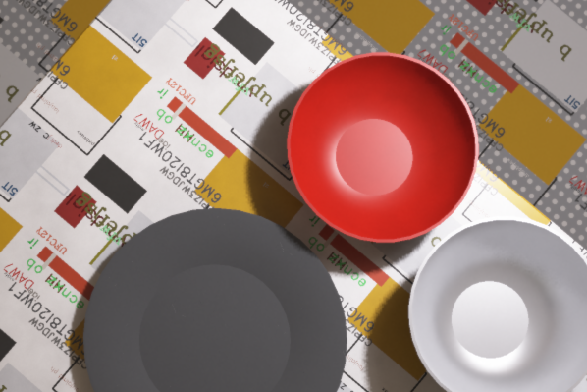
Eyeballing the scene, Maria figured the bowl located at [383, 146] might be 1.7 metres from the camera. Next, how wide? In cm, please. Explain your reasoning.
Distance: about 146.4 cm
Endpoints: (288, 147), (477, 147)
Size in the image = 477 - 288 = 189 px
Focal length: about 1440 px
Actual size = distance * size in the image / focal length = 146.4 * 189 / 1440 = 19.2 cm
